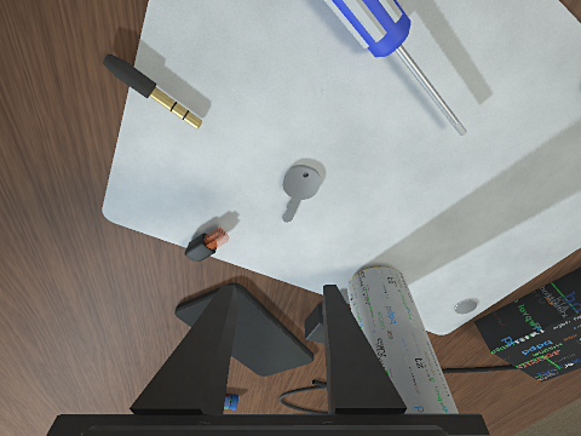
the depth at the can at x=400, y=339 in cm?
The depth is 20.5 cm.
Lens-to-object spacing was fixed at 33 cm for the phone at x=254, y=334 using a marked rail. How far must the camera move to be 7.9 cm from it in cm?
That comes to 25.1 cm.
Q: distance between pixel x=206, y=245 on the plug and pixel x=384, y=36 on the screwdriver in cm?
It comes to 18.4 cm.
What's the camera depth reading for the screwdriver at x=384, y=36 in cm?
It's 14.4 cm away.
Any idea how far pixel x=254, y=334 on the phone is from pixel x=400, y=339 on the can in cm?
16.9 cm
